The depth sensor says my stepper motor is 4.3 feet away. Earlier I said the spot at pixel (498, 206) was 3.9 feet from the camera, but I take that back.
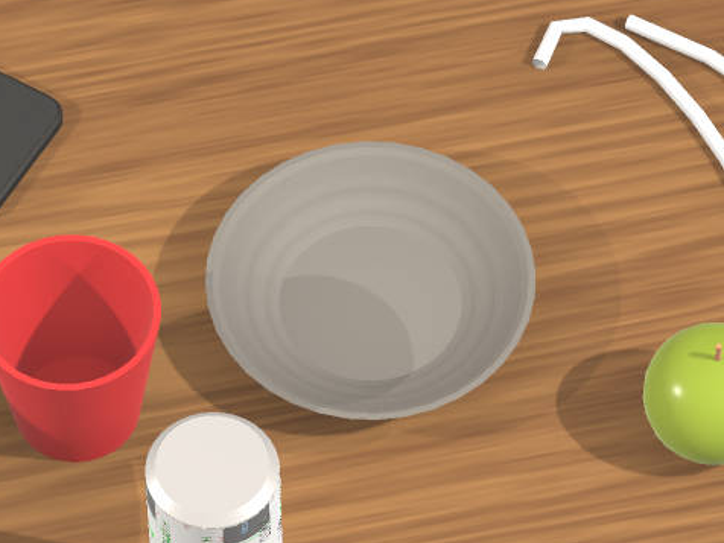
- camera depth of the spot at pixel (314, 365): 8 feet.
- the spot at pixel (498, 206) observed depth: 8.1 feet.
